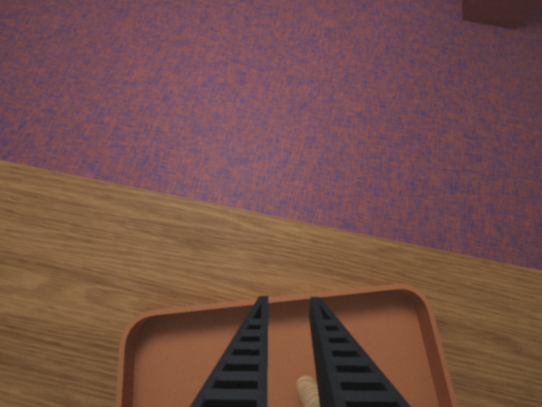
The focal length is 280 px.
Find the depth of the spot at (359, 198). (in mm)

1113 millimeters

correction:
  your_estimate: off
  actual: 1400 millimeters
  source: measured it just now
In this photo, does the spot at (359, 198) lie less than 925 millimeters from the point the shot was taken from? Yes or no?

no

